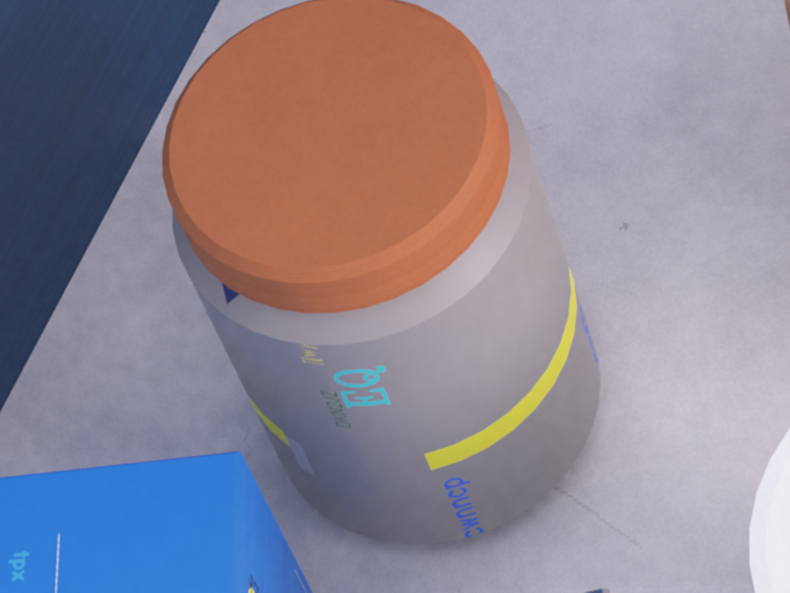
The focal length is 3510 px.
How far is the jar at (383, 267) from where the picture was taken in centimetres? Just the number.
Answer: 65.5
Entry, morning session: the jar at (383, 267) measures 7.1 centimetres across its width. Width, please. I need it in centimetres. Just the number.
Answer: 7.1
